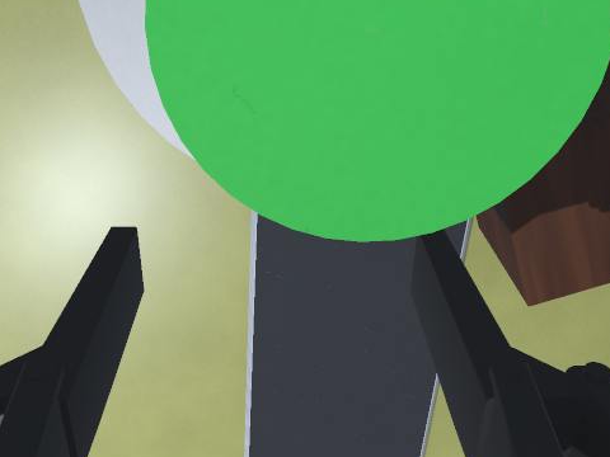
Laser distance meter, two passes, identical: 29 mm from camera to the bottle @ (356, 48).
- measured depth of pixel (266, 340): 168 mm.
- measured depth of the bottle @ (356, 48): 29 mm.
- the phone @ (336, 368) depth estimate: 173 mm.
